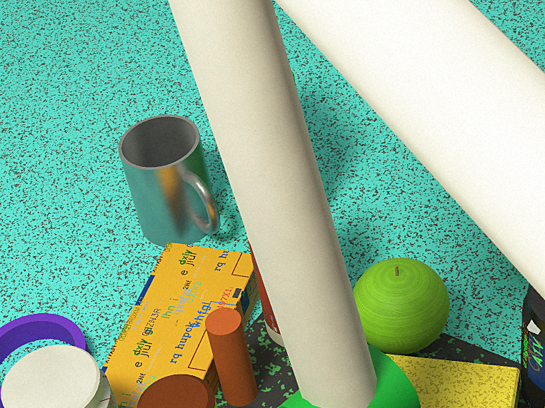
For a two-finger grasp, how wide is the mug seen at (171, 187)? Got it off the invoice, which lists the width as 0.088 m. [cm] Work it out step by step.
Real size ≈ 8.8 cm (your figure)
No estimate is needed, so the answer is 8.8 cm.
